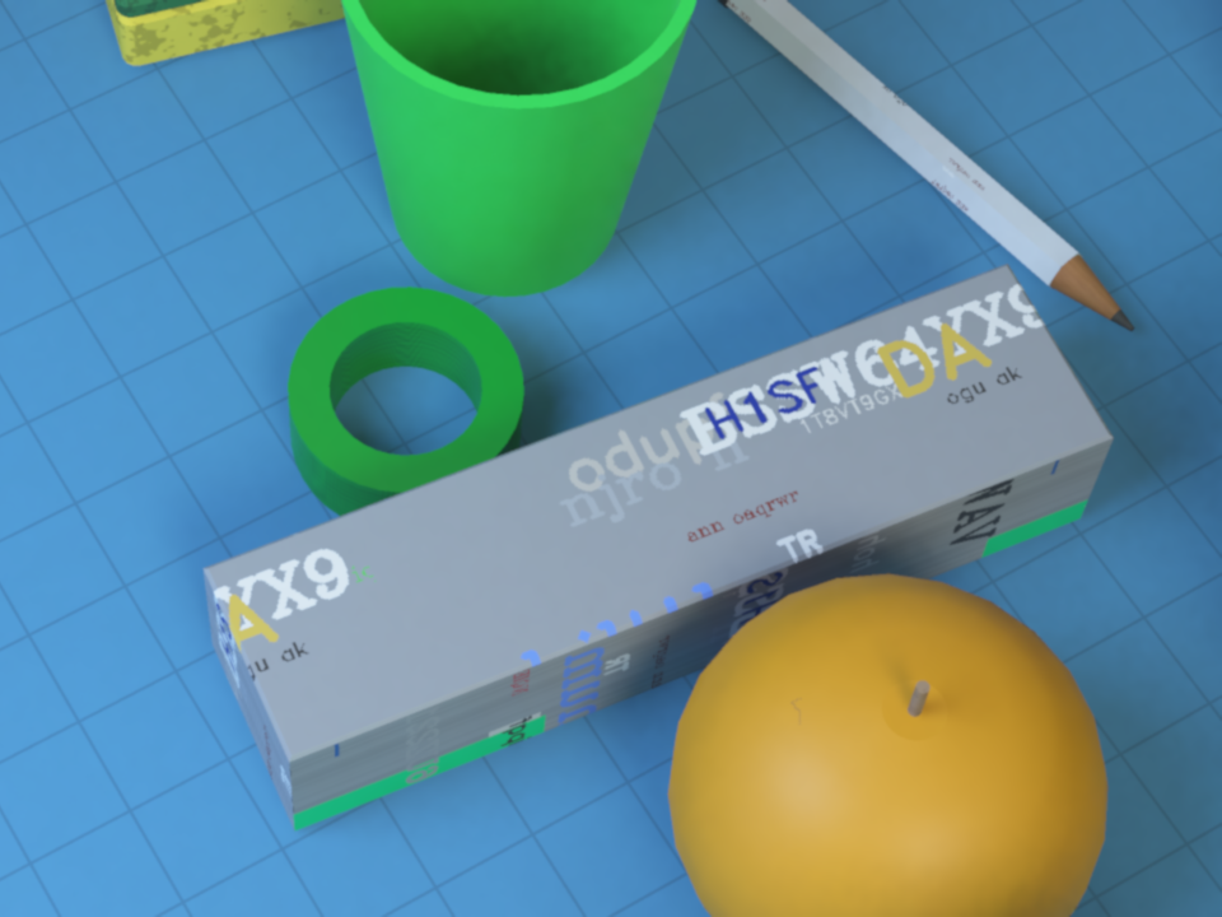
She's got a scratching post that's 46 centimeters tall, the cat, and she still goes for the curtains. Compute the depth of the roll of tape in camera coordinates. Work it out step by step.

Actual size ~ 5.0 cm
Opposite edges: (290, 428), (510, 344)
Size in pixels = sqrt((510 - 290)**2 + (428 - 344)**2) = 235 px
Focal length ~ 3180 px
Distance = focal length * actual size / size in pixels = 3180 * 5.0 / 235 = 67.7 cm
